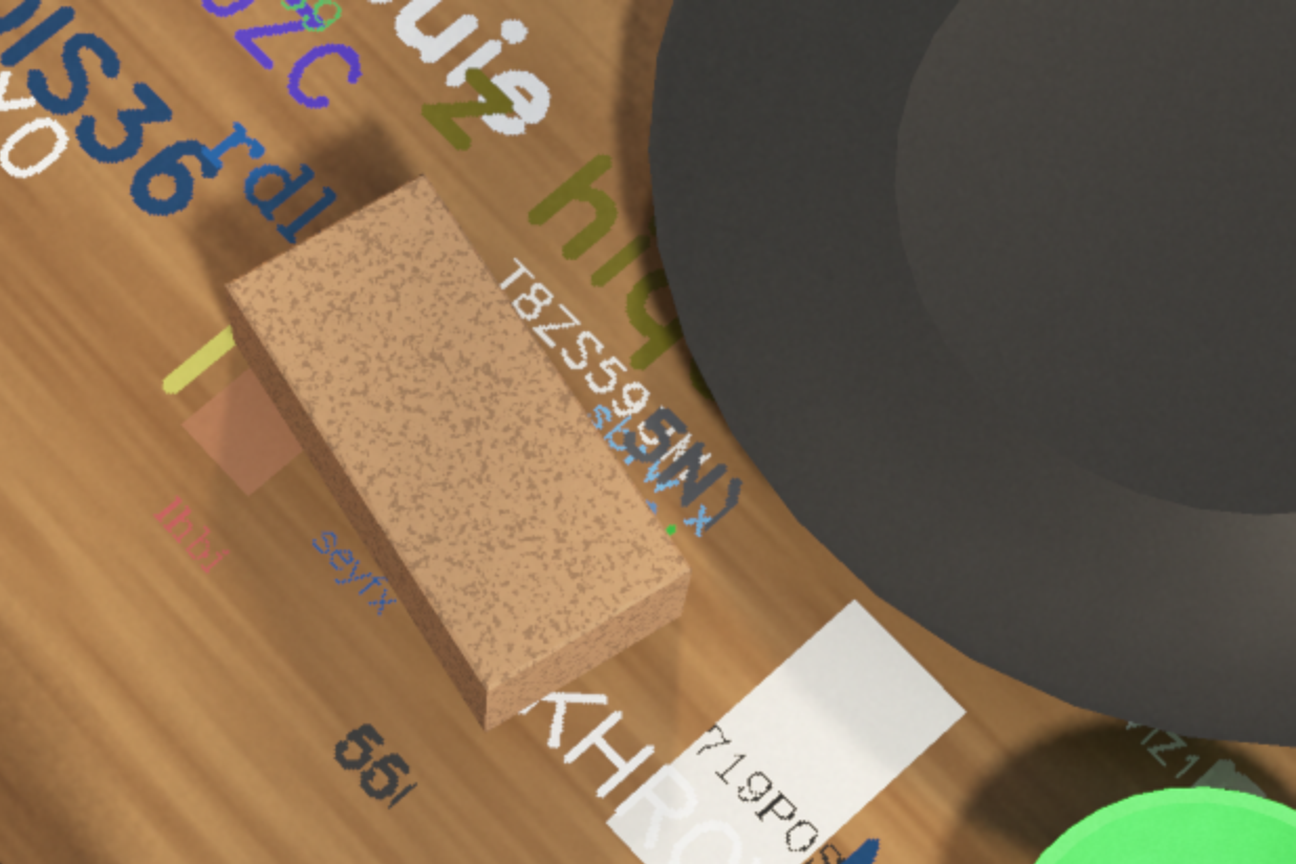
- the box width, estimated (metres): 0.052
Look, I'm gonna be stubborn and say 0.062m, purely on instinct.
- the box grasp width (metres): 0.052
